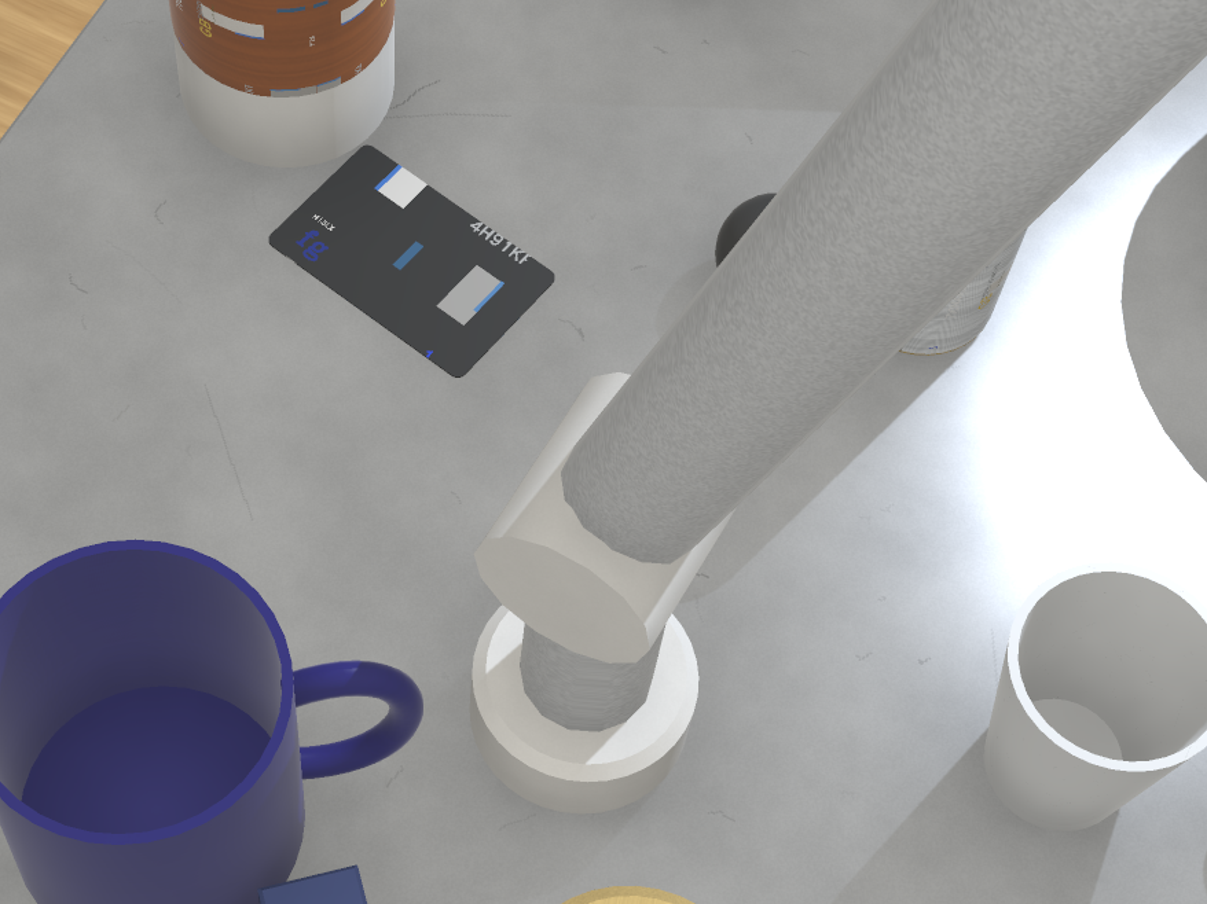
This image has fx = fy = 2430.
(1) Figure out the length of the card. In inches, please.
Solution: 3.4 in
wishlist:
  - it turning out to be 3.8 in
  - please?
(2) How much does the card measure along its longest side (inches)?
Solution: 3.4 in
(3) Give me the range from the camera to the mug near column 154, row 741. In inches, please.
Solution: 29.3 in
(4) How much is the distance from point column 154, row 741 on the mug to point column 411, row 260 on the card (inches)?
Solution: 7.7 in
